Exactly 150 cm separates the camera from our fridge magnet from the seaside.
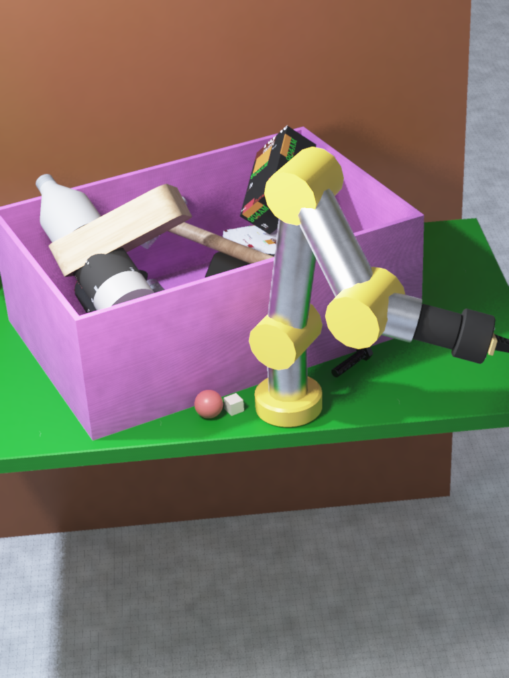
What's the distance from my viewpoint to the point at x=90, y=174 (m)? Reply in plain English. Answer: The distance from the camera to the point at x=90, y=174 is 2.68 m.
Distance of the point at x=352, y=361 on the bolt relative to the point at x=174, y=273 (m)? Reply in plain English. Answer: In the real scene, the point at x=352, y=361 on the bolt and the point at x=174, y=273 are separated by 0.45 m, point to point.
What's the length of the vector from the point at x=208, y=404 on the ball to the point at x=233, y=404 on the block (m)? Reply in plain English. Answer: A string stretched from the point at x=208, y=404 on the ball to the point at x=233, y=404 on the block would measure 0.04 m.
